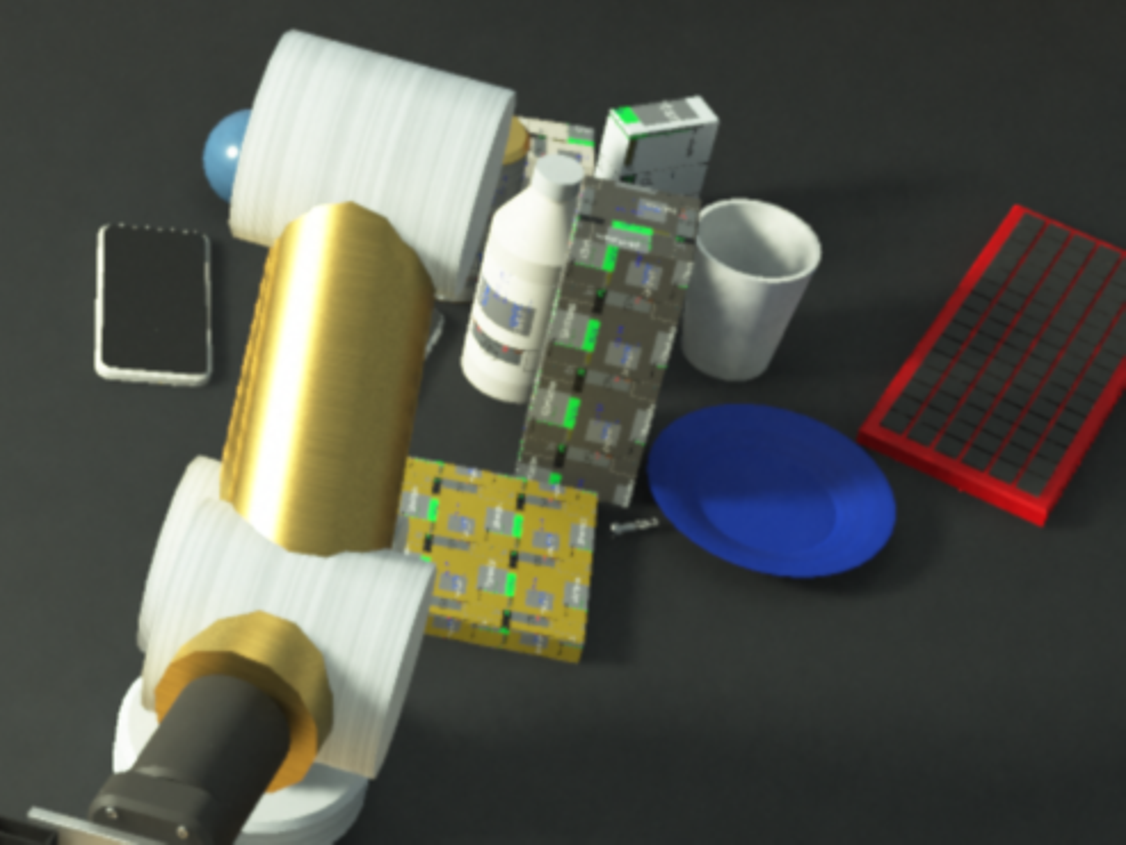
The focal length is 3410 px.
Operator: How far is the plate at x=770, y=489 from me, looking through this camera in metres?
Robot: 2.14 meters
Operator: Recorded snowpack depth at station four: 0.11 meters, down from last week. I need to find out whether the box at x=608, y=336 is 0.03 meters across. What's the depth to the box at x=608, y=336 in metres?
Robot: 2.03 meters
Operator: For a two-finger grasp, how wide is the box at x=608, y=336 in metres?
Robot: 0.07 meters
